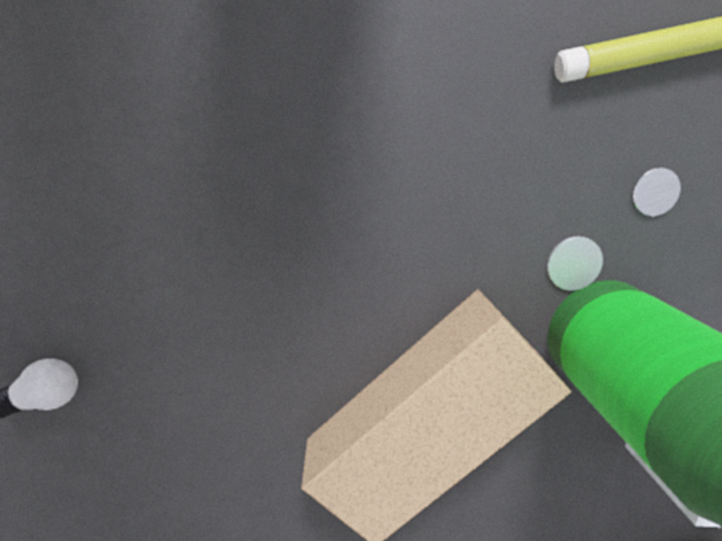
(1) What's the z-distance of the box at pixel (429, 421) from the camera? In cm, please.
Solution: 18.9 centimetres
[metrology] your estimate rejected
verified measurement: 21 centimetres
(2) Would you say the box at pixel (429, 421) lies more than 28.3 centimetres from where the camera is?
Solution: No
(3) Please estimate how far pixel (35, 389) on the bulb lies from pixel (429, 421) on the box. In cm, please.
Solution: 17.3 centimetres
